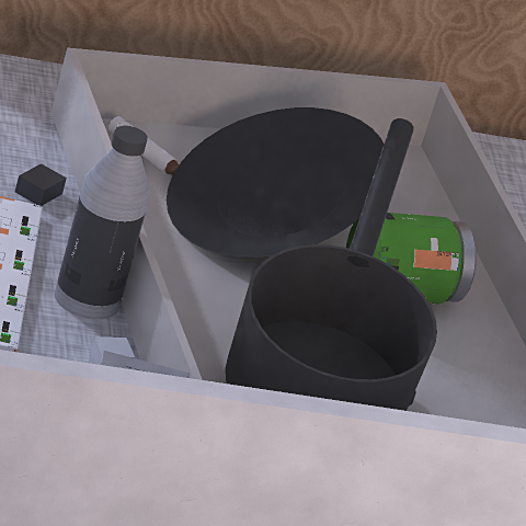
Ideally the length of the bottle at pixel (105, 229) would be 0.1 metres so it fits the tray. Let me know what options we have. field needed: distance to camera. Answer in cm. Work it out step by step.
Physical size ≈ 18.5 cm
Opposite edges: (82, 317), (132, 127)
Size in the image = √((132 − 82)² + (317 − 127)²) = 196 px
Focal length ≈ 3390 px
Depth = focal length × physical size / size in the image = 3390 × 18.5 / 196 = 320.0 cm
